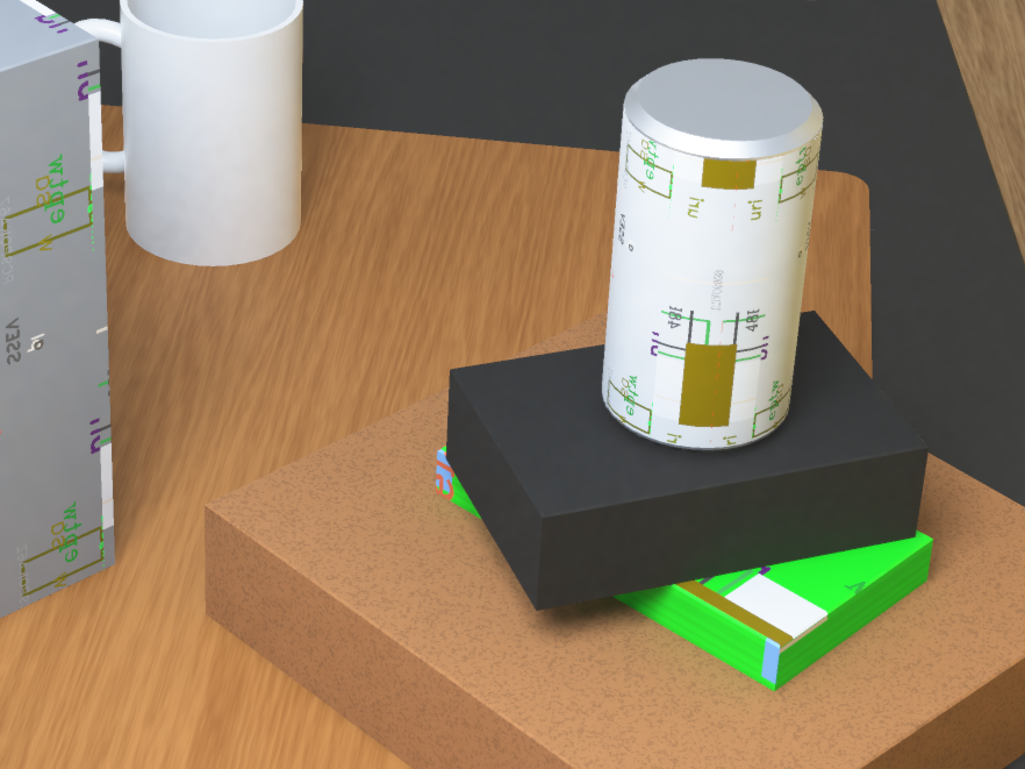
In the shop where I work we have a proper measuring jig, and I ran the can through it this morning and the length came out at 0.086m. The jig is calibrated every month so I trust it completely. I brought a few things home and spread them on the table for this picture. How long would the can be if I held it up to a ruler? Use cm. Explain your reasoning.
Actual span ≈ 8.6 cm (as stated)
There's nothing to calculate: the length is 8.6 cm.
